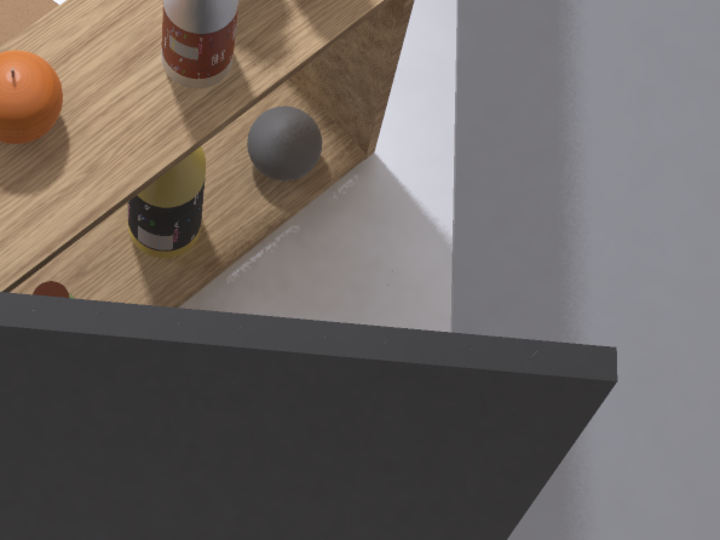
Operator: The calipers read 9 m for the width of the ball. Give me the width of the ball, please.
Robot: Roughly 0.06 m. The 9 m figure must have the wrong number or unit.
